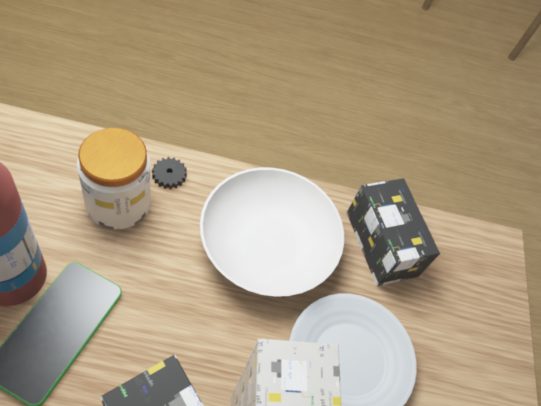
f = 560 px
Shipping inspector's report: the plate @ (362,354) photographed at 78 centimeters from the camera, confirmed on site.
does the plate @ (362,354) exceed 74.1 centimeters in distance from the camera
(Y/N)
Y.
